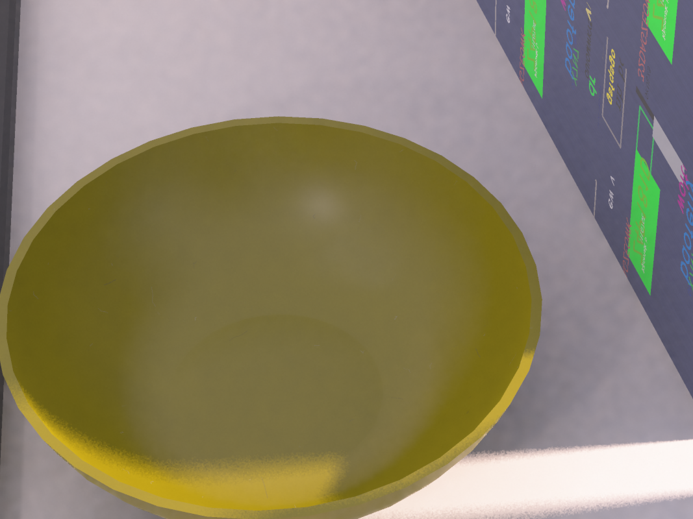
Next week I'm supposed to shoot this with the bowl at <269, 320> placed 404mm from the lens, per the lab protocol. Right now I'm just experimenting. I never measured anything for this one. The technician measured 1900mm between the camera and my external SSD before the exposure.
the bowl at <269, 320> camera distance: 725mm
